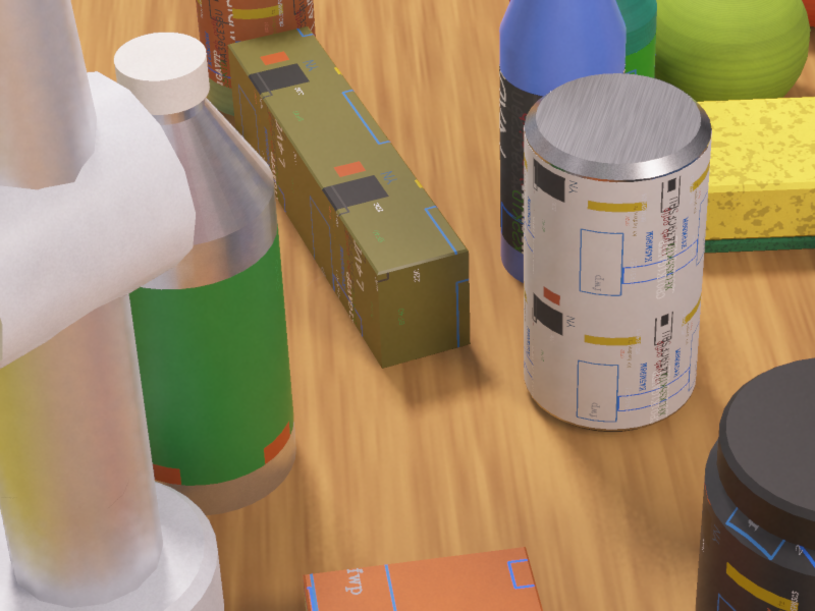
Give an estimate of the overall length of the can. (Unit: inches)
roughly 5.2 inches
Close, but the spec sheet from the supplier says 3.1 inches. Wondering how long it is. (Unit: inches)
3.1 inches
